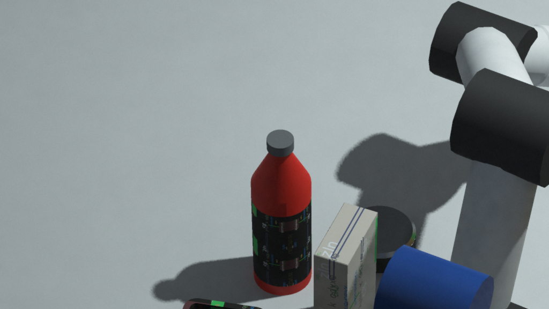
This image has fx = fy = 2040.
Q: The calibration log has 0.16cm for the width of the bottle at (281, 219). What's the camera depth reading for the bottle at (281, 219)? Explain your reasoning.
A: 0.16cm can't be right, so I'll go by the picture.
Actual size ~ 6.7 cm
Edge pixels: (251, 212), (311, 212)
Size in the image = 311 - 251 = 60 px
Distance from the camera = focal length * actual size / size in the image = 2040 * 6.7 / 60 = 227.8 cm
